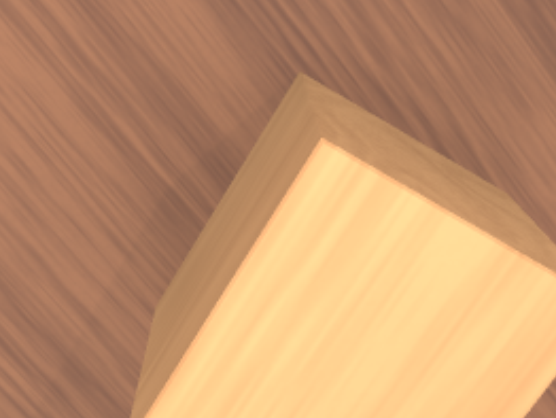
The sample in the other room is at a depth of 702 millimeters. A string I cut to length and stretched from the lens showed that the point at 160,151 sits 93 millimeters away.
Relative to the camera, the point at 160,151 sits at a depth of 93 millimeters.
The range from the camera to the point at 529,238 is 76 millimeters.
